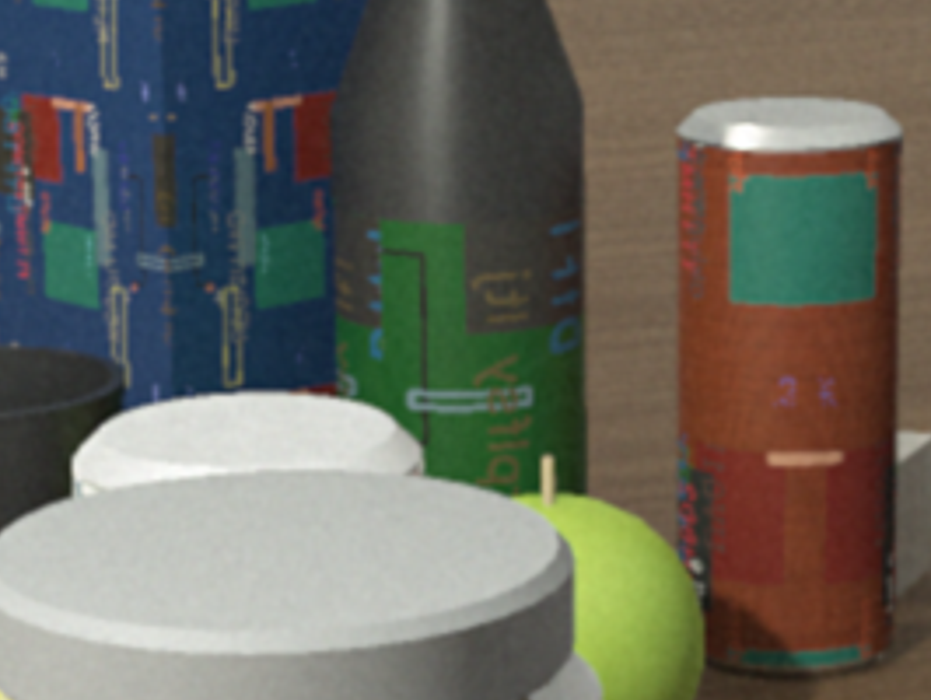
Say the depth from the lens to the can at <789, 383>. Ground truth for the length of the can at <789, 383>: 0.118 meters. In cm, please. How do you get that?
Real size = 11.8 cm, as given
Edge pixels: (789, 99), (789, 680)
Size in the image = 680 − 99 = 581 px
Focal length ≈ 3310 px
Distance from the camera = focal length × real size ÷ size in the image = 3310 × 11.8 ÷ 581 = 67.2 cm
